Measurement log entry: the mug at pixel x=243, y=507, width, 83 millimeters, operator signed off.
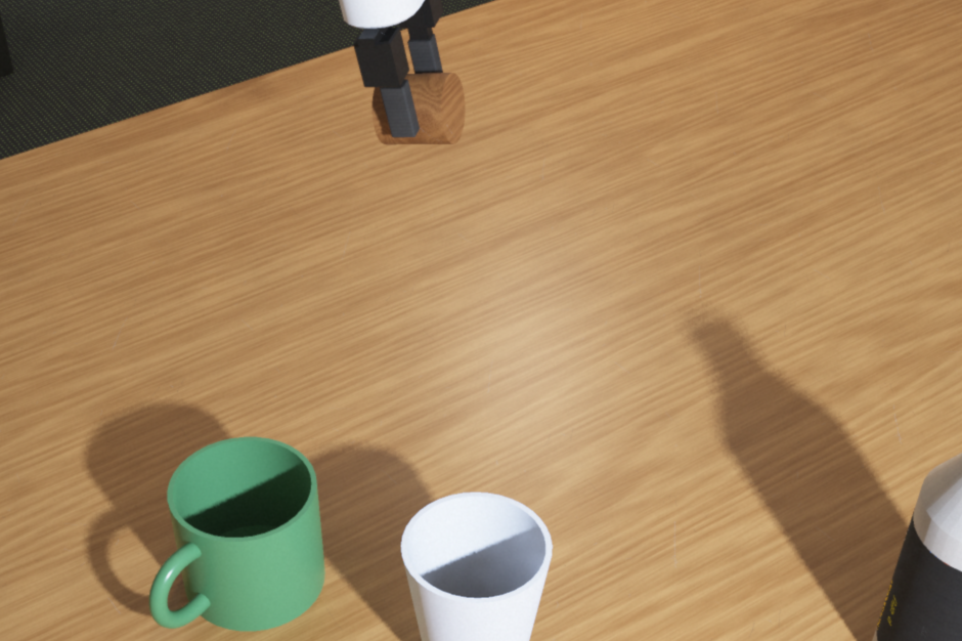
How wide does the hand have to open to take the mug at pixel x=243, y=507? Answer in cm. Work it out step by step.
True size = 8.3 cm (your figure)
So the width is 8.3 cm.
